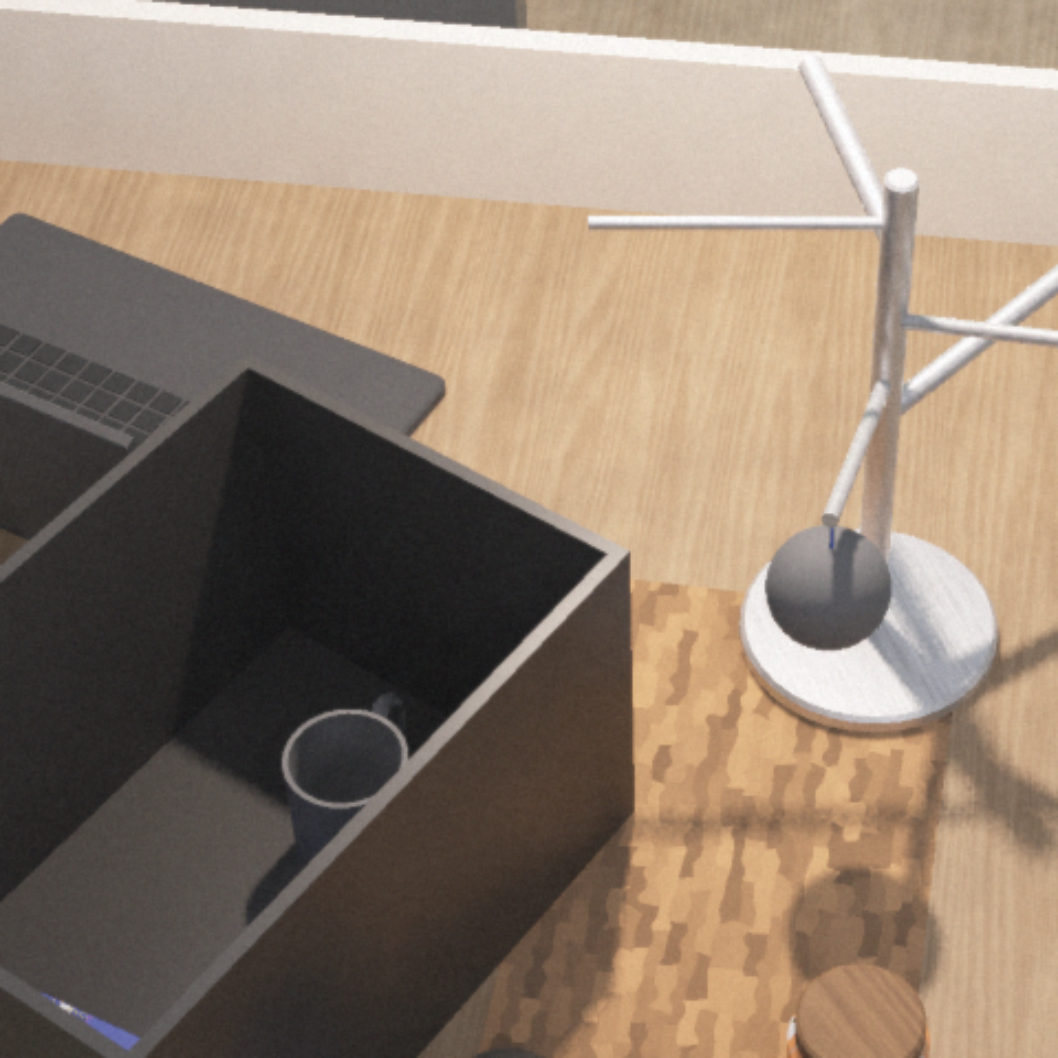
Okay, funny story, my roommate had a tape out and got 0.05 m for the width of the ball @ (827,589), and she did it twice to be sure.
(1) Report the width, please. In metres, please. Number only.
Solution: 0.05
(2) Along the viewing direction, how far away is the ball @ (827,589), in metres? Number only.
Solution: 1.11
